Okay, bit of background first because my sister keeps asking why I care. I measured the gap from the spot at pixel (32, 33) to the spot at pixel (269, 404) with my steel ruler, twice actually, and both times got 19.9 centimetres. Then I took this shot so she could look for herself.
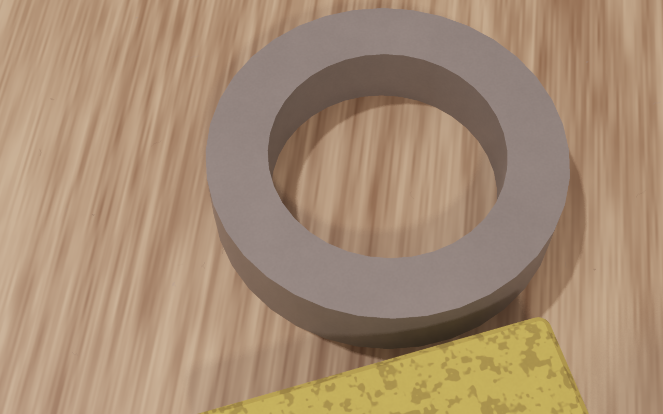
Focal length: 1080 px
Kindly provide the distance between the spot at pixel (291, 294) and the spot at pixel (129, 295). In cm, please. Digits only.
6.5
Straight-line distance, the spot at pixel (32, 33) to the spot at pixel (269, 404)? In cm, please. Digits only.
19.9
